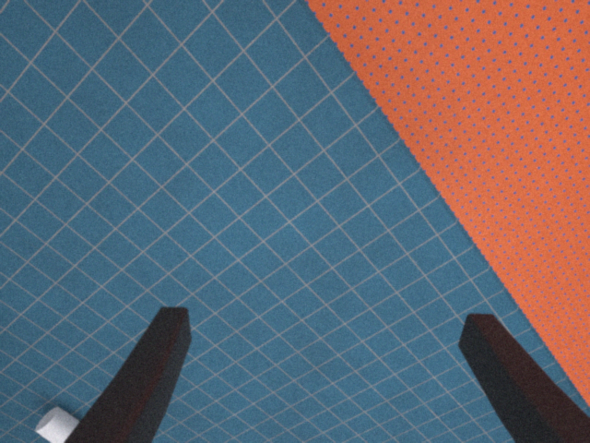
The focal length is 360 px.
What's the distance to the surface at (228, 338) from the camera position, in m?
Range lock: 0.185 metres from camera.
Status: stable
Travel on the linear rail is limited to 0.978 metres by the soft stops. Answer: 0.185 metres
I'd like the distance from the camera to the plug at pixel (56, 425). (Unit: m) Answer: 0.201 metres
